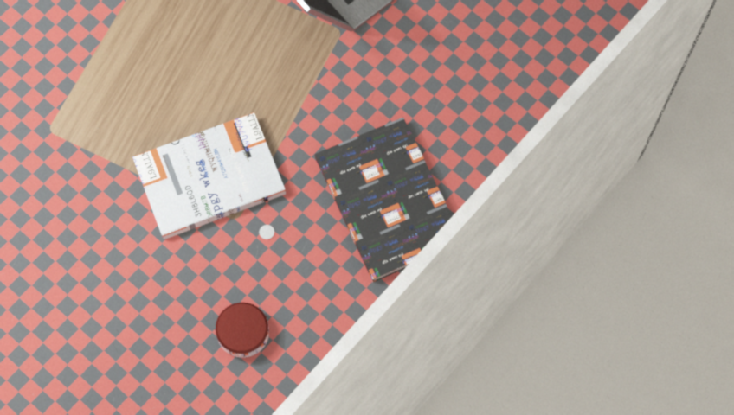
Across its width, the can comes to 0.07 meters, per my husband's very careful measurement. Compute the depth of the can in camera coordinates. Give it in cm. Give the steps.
Physical size = 7.0 cm, as given
Edges: (215, 330), (268, 330)
Apparent size = 268 - 215 = 53 px
Focal length ≈ 1530 px
Distance from the camera = focal length · physical size / apparent size = 1530 · 7.0 / 53 = 202.1 cm
